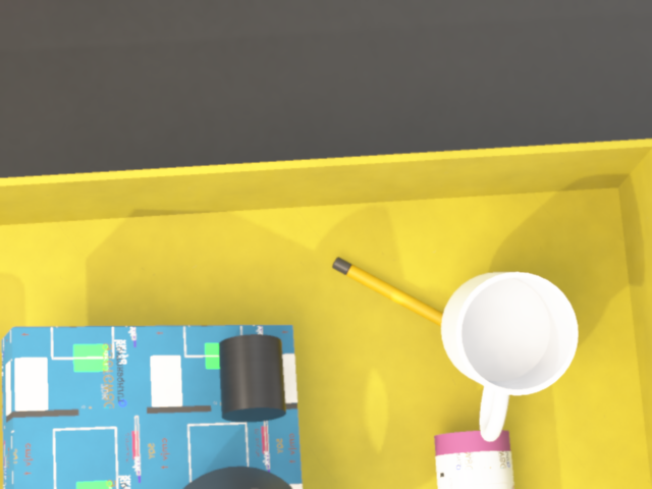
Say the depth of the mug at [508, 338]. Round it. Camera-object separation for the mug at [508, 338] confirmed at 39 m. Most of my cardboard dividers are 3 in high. I think there's been a mix-up: it looks like 39 in, not 39 m.
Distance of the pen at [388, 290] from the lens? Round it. 40 in
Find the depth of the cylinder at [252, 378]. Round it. 36 in
